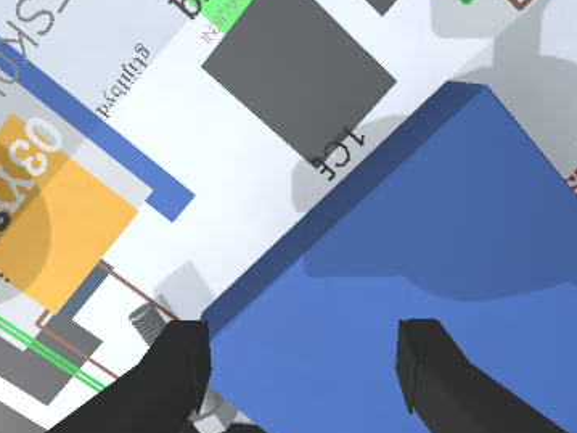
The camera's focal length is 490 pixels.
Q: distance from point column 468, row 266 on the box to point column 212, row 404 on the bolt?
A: 12.6 centimeters
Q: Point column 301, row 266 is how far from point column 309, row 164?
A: 4.9 centimeters
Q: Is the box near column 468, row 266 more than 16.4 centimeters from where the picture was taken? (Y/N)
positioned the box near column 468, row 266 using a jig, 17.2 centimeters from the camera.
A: Y
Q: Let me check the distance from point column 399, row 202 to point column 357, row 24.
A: 7.4 centimeters
